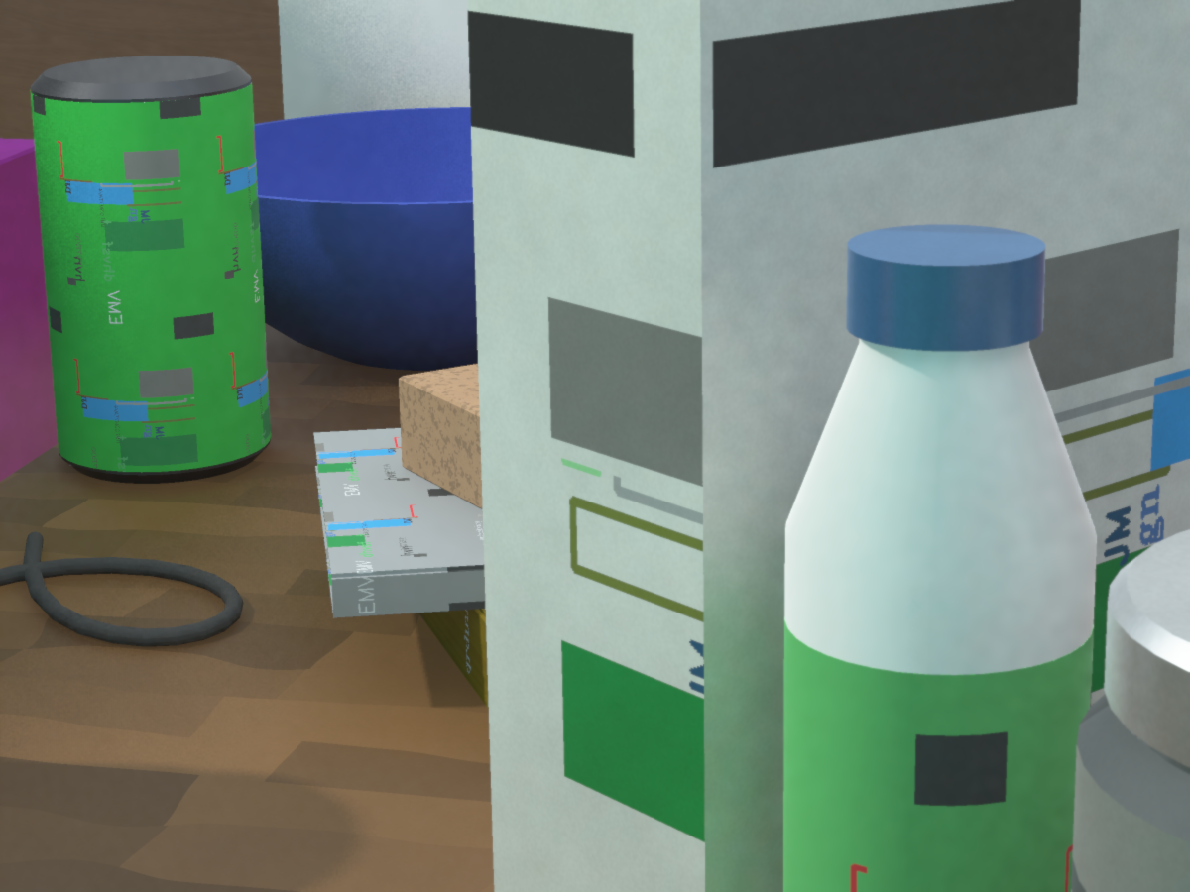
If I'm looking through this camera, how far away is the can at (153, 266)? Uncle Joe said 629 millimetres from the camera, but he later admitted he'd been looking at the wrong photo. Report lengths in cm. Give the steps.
True size ~ 6.5 cm
Opposite edges: (44, 275), (261, 263)
Apparent size = sqrt((261 - 44)**2 + (275 - 263)**2) = 217 px
Focal length ~ 2620 px
Depth = focal length * true size / apparent size = 2620 * 6.5 / 217 = 78.5 cm
